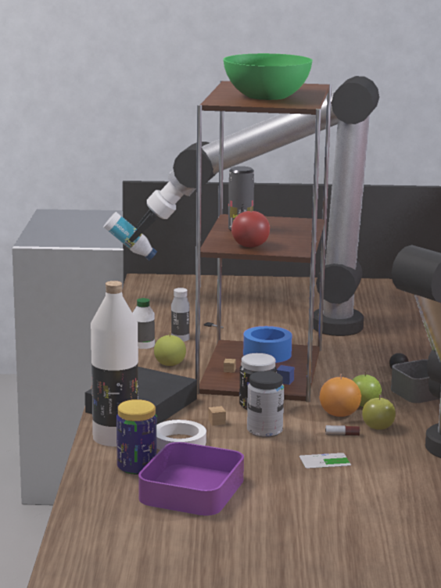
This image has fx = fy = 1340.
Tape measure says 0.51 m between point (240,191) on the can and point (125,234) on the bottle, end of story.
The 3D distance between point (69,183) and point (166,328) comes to 1.89 m.
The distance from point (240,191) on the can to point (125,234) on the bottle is 0.51 m.
